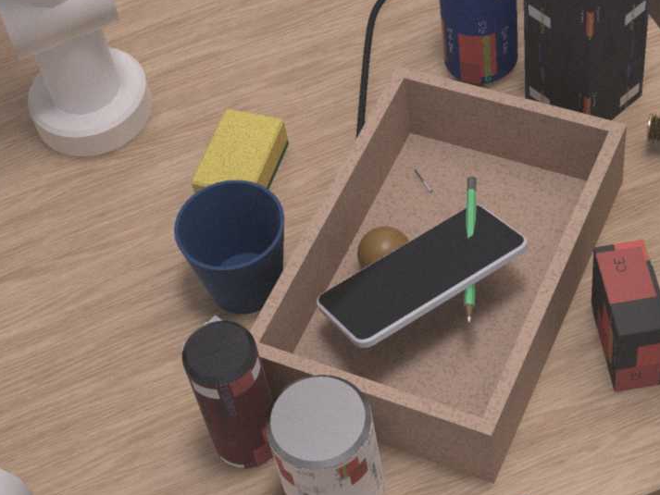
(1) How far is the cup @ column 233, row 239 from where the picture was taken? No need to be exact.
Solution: roughly 48 inches
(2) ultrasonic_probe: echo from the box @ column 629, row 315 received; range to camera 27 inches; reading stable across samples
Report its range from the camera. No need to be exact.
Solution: 27 inches
